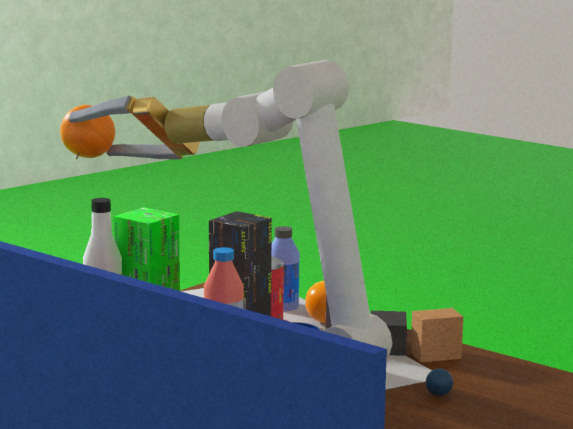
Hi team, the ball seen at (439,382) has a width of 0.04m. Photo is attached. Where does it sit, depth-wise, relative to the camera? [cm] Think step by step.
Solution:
True size = 4.0 cm (given)
Edge pixels: (425, 382), (453, 382)
Apparent size = 453 - 425 = 28 px
Focal length ≈ 1460 px
Distance = focal length * true size / apparent size = 1460 * 4.0 / 28 = 208.6 cm
